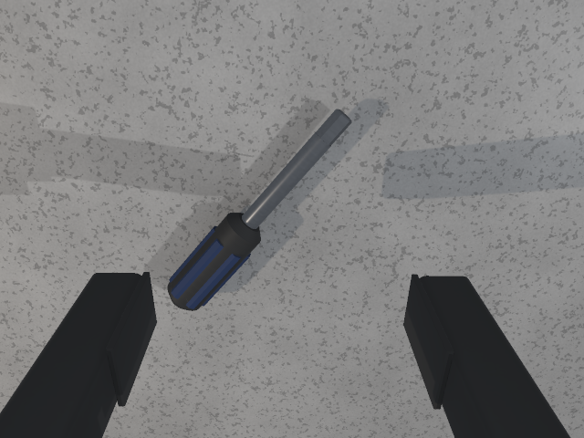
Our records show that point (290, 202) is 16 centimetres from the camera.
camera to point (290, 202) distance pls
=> 16 centimetres.
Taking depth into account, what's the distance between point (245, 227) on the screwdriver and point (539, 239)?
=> 11 centimetres.
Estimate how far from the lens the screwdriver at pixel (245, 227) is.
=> 15 centimetres.
